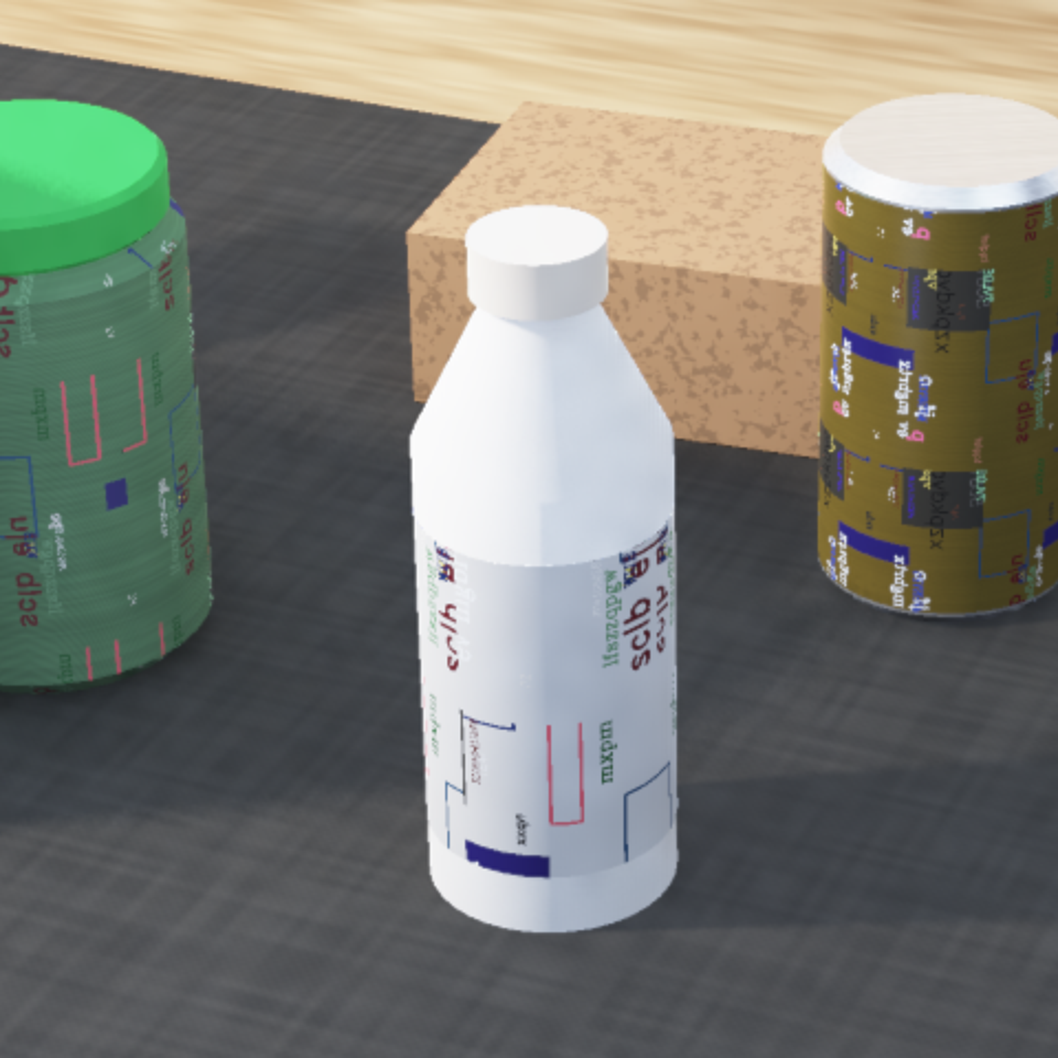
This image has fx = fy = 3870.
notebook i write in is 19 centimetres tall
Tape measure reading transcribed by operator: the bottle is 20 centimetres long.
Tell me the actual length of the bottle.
20 centimetres
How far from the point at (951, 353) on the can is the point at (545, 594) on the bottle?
19.8 centimetres
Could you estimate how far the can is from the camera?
114.9 centimetres
